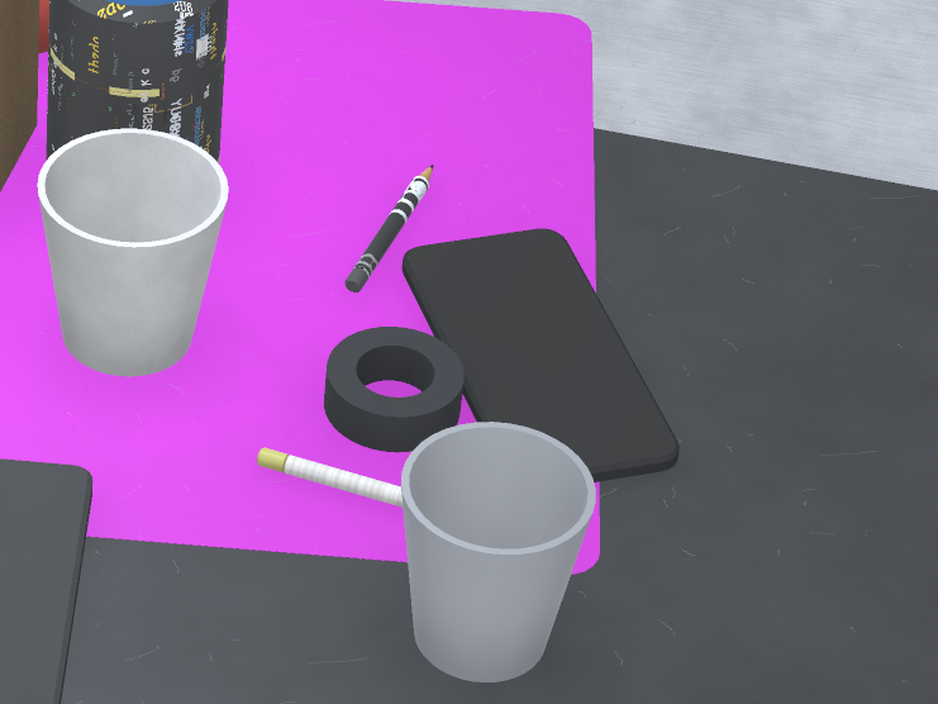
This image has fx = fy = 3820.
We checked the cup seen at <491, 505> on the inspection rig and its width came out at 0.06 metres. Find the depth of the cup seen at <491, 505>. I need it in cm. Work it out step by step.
True size ≈ 6.0 cm (from the question)
Endpoints: (405, 523), (569, 578)
Size in pixels = √((569 − 405)² + (578 − 523)²) = 173 px
Depth = focal length × true size ÷ size in pixels = 3820 × 6.0 ÷ 173 = 132.5 cm
